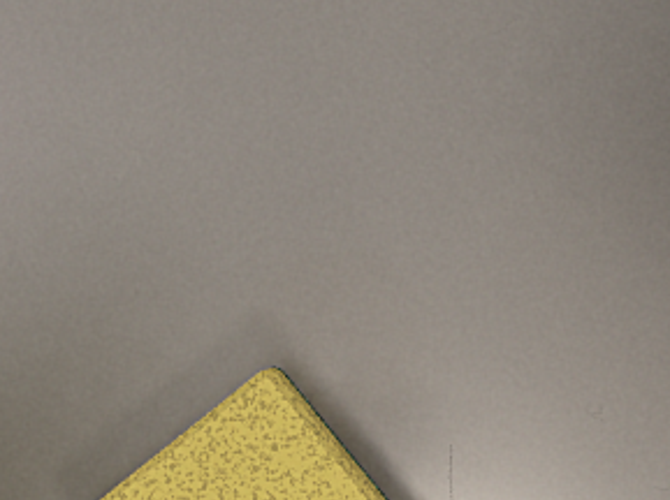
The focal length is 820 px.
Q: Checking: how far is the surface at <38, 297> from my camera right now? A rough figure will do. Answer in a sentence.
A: The surface at <38, 297> has a depth from the camera of 9 inches.
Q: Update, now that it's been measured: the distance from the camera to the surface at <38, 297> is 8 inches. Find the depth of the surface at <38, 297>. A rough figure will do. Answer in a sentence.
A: The surface at <38, 297> is at a depth of 8 inches.
